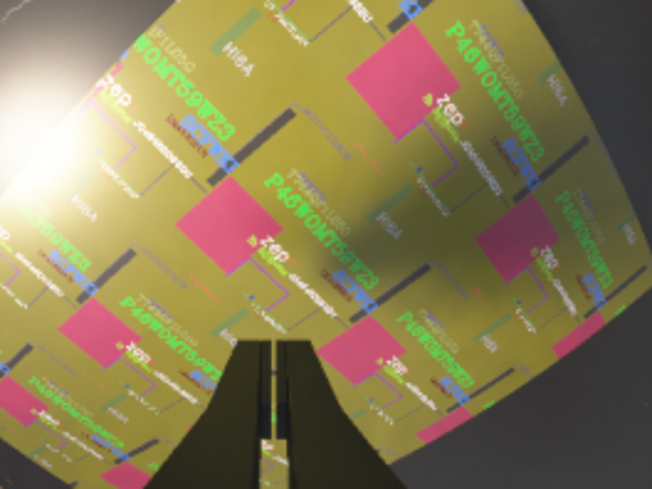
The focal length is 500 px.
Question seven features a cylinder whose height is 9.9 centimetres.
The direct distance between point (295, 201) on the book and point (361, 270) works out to 2.8 centimetres.
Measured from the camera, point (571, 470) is 22.3 centimetres away.
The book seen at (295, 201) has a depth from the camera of 12.7 centimetres.
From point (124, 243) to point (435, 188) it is 8.5 centimetres.
